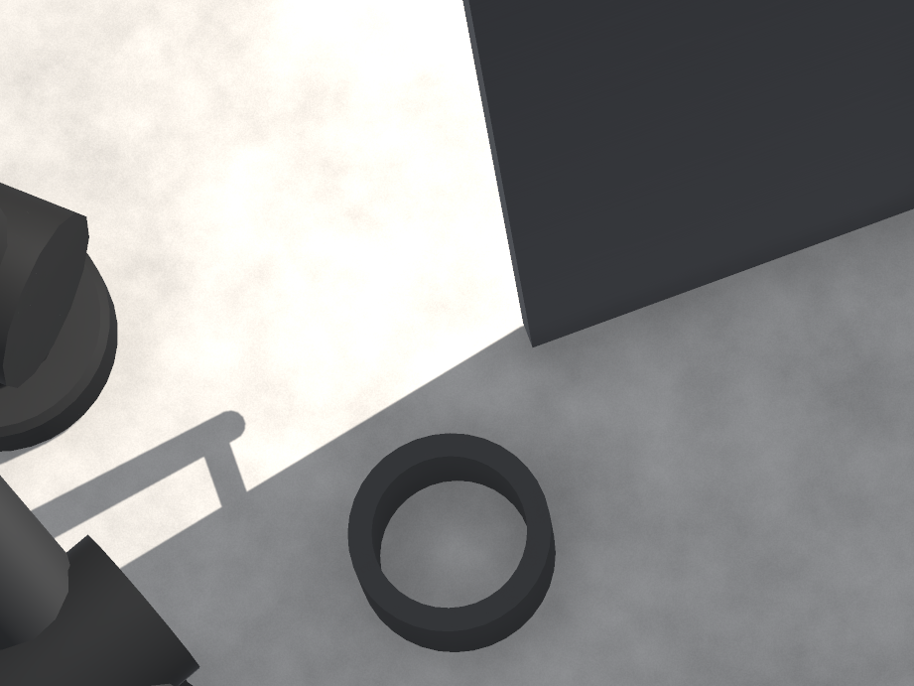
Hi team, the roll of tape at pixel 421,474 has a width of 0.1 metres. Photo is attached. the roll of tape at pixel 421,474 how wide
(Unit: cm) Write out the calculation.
Actual size ~ 10.0 cm (as stated)
No estimate is needed, so the answer is 10.0 cm.
